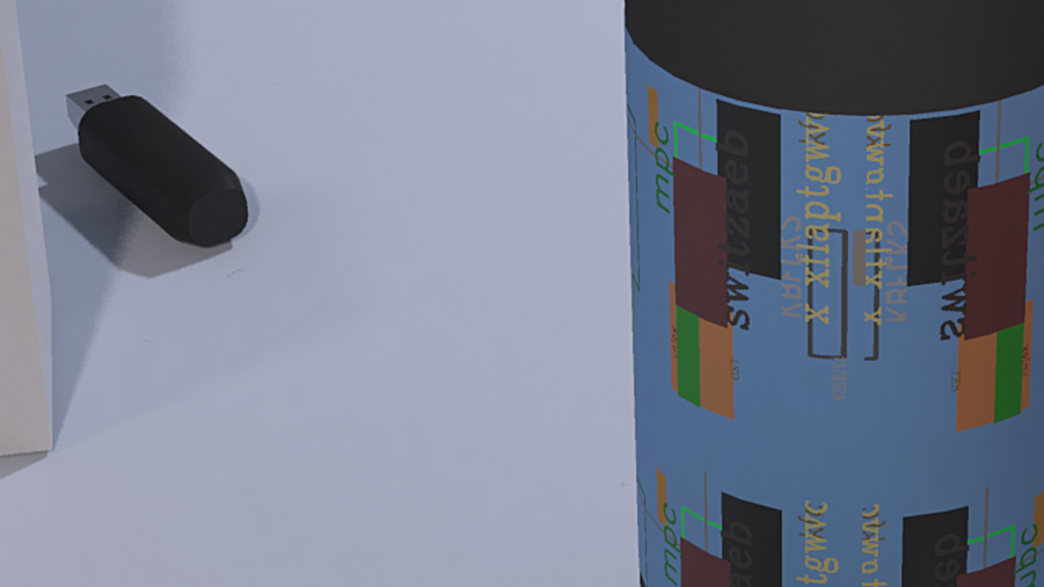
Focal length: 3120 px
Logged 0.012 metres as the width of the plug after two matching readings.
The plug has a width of 0.012 metres.
